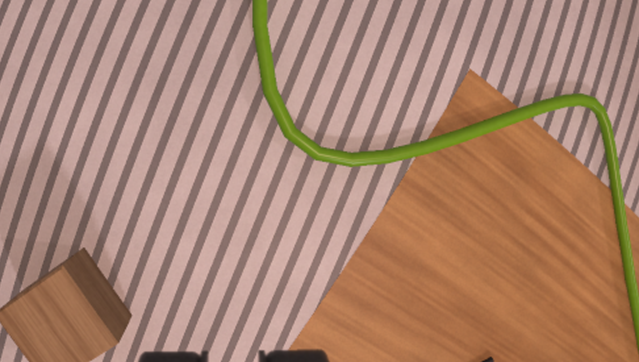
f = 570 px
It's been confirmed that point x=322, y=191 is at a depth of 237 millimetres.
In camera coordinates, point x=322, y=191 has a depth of 237 millimetres.
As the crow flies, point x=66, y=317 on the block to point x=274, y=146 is 107 millimetres.
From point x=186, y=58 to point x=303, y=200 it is 76 millimetres.
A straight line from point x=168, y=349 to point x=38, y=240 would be 74 millimetres long.
